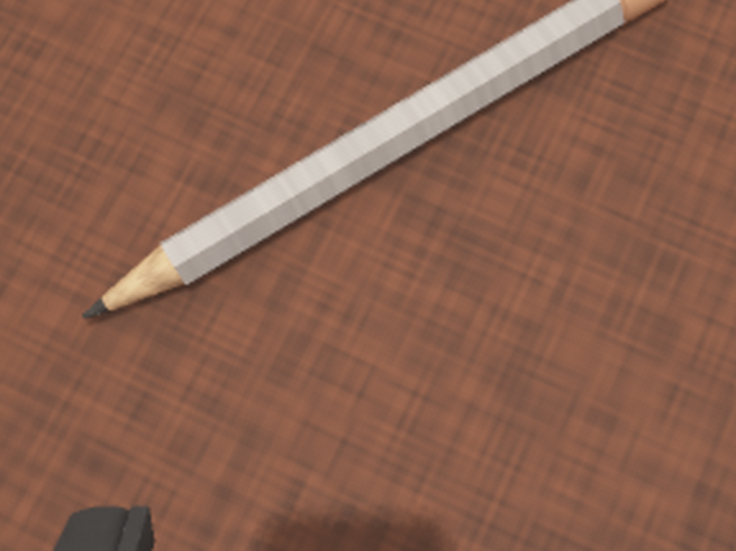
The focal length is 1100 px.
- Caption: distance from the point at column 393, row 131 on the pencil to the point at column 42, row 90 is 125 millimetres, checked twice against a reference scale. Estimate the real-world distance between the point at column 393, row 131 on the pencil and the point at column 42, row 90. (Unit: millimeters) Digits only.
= 125
